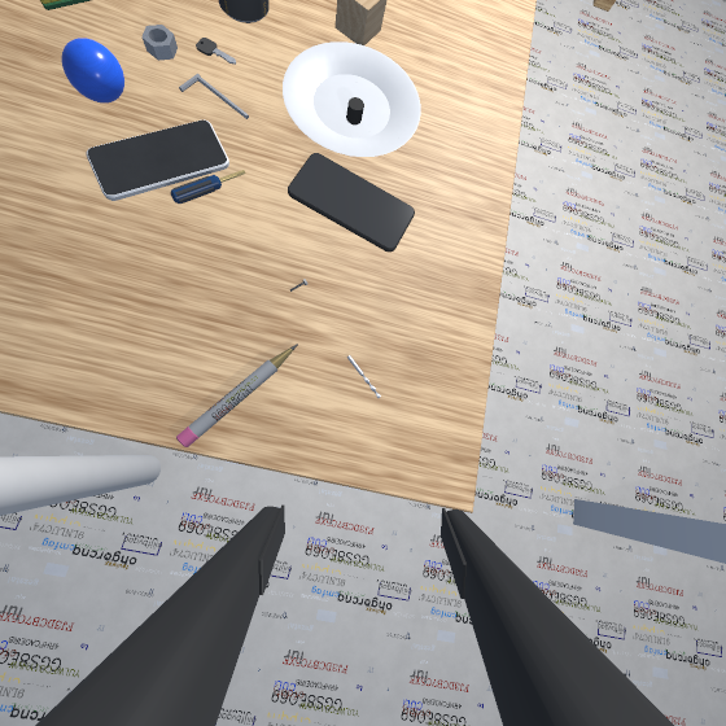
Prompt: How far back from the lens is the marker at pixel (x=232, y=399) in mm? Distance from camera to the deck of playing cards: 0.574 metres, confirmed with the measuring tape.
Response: 374mm.

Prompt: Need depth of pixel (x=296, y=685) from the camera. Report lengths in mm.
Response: About 1101mm.

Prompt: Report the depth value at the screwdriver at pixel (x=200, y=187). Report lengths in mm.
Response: I'd estimate 421mm.

